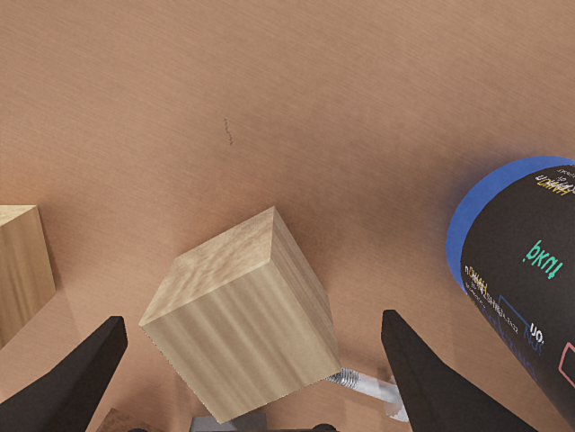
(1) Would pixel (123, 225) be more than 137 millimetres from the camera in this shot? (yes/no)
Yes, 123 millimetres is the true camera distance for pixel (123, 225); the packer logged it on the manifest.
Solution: no
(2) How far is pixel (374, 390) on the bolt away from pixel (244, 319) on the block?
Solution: 65 millimetres
